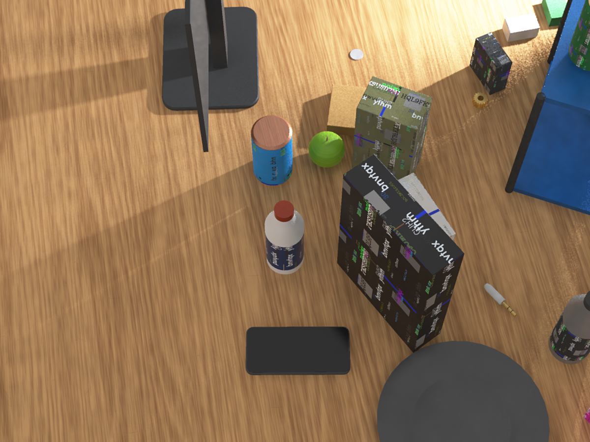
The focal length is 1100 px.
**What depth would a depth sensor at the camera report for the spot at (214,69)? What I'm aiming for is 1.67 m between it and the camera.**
1.94 m

